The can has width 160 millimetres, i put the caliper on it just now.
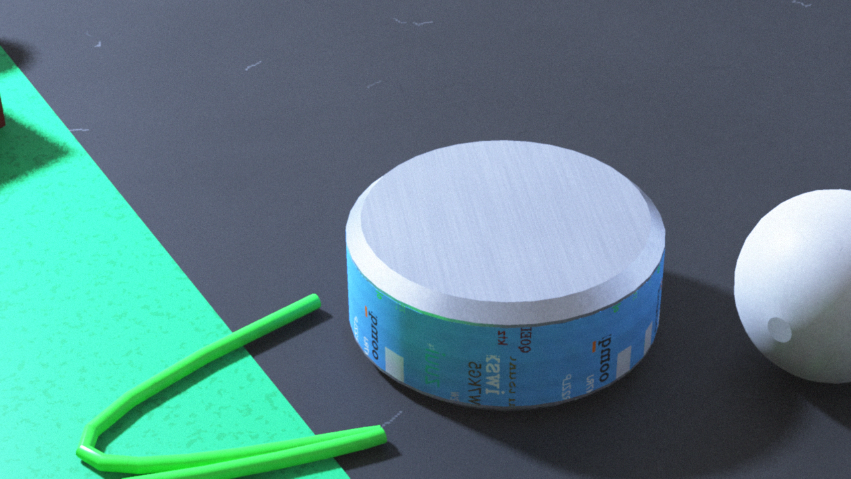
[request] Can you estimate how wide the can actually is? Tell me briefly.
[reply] 160 millimetres wide.
